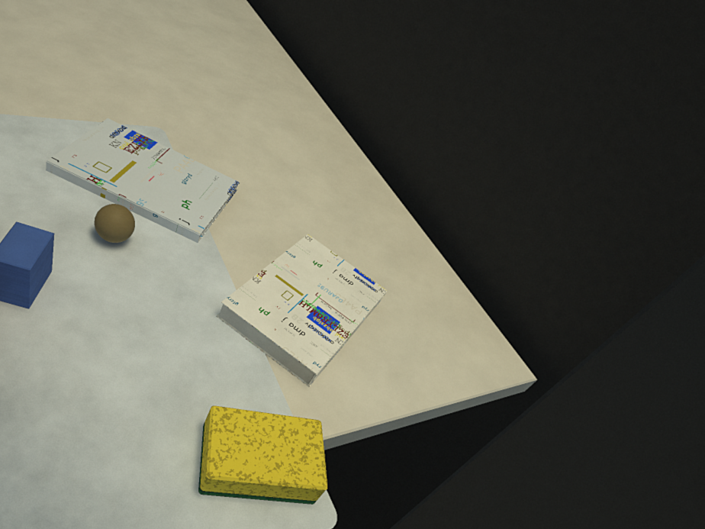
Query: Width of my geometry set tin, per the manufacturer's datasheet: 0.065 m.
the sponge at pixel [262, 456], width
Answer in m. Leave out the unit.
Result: 0.069
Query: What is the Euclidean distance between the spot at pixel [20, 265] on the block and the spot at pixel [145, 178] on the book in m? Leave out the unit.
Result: 0.229
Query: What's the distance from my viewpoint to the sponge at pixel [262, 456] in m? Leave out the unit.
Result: 0.44
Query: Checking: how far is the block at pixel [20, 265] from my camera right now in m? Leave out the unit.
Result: 0.455
